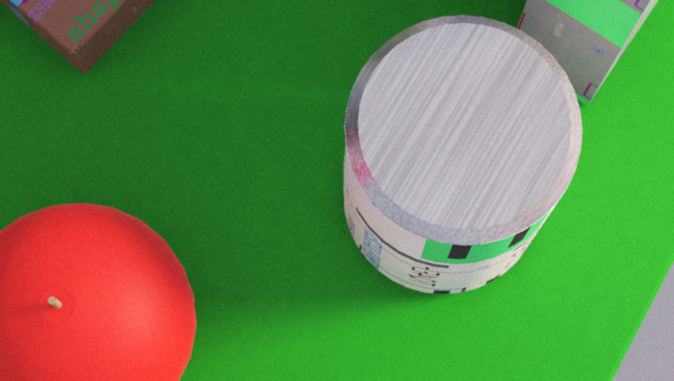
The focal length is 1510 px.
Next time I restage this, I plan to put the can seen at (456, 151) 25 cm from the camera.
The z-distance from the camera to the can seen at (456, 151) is 46.4 cm.
